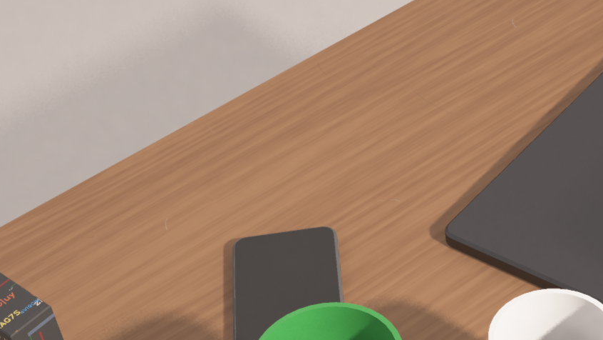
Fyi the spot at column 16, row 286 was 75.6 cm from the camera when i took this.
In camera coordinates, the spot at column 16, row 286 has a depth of 75.6 cm.
